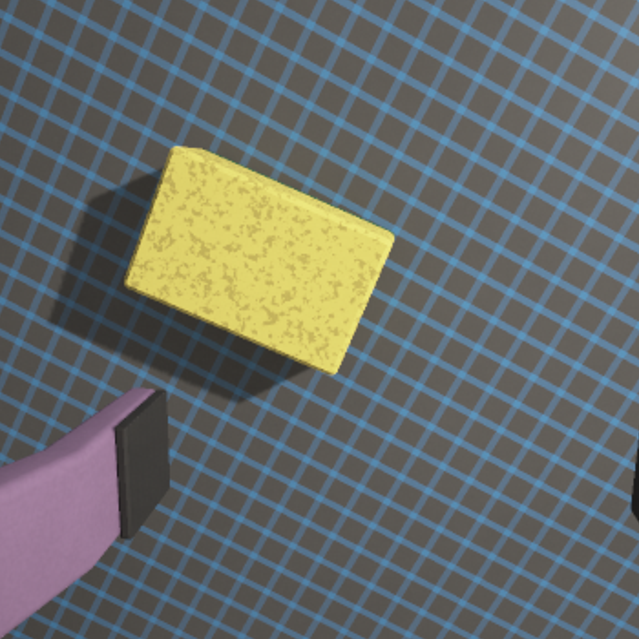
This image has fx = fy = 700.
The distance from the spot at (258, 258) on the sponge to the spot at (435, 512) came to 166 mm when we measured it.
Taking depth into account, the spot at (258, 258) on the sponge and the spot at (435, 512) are 166 mm apart.
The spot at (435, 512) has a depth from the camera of 366 mm.
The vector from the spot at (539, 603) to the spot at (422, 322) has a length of 167 mm.
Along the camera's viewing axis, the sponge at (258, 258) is 306 mm out.
